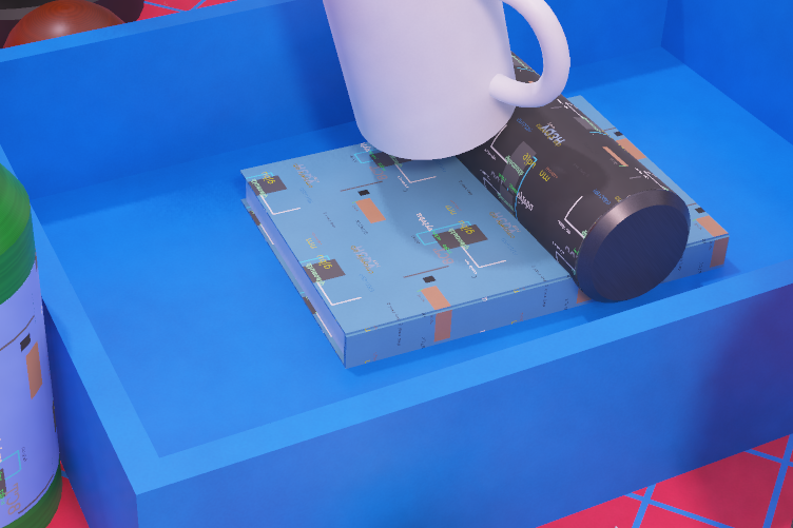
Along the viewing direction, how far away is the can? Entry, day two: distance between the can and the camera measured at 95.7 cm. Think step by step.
Distance: about 95.7 cm (your figure)
No estimate is needed, so the answer is 95.7 cm.
